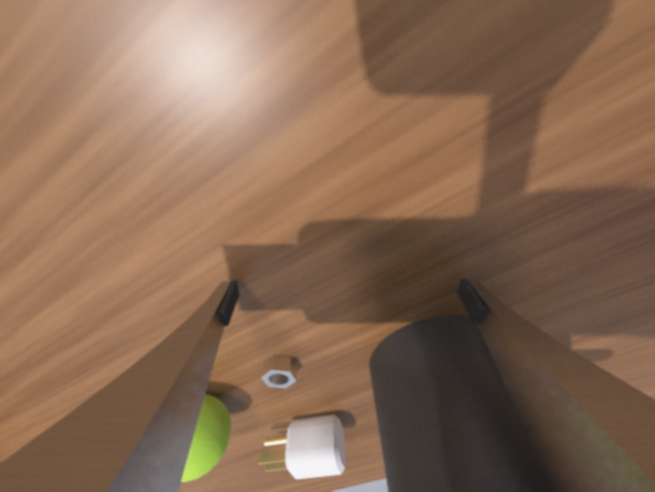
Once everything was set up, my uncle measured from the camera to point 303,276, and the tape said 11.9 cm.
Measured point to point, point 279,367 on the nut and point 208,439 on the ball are 5.1 cm apart.
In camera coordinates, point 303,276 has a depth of 11.9 cm.
